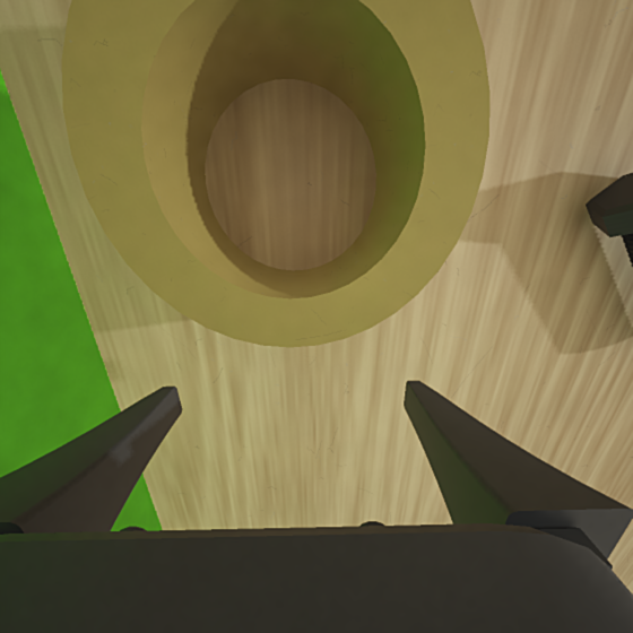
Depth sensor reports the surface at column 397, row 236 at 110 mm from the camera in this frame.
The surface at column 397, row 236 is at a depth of 110 mm.
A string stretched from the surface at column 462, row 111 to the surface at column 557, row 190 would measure 130 mm.
